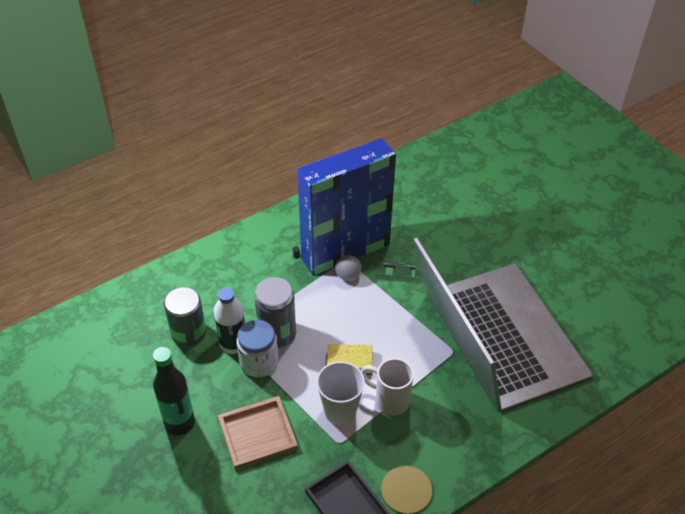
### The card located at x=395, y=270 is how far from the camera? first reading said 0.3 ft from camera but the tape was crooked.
6.4 ft

